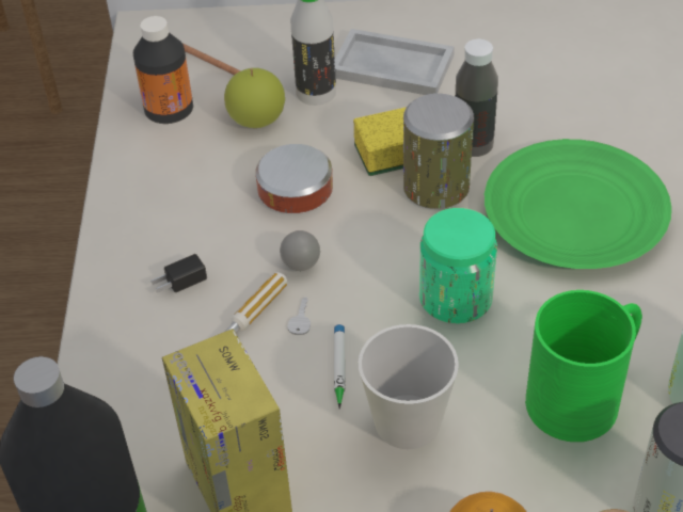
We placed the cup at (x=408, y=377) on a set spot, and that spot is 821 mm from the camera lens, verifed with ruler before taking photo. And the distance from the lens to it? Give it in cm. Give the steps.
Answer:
Distance = 82.1 cm (given)
So the depth is 82.1 cm.
